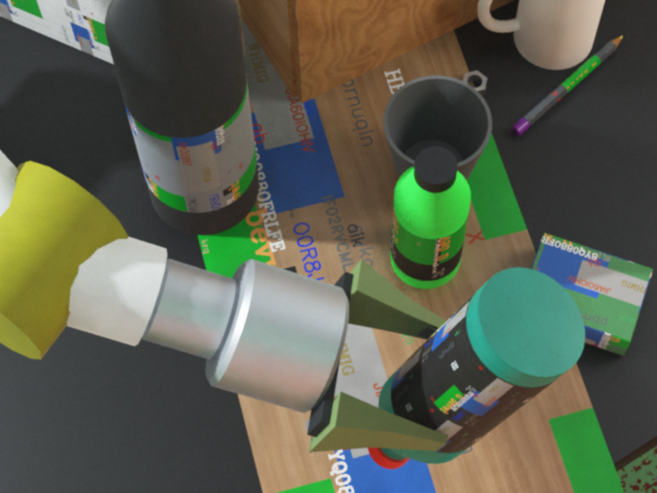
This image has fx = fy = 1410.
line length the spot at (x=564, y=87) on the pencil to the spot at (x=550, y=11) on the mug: 7.8 centimeters
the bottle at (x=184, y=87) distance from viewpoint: 91.5 centimeters
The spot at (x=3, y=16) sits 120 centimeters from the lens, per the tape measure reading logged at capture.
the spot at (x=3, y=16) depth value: 120 centimeters
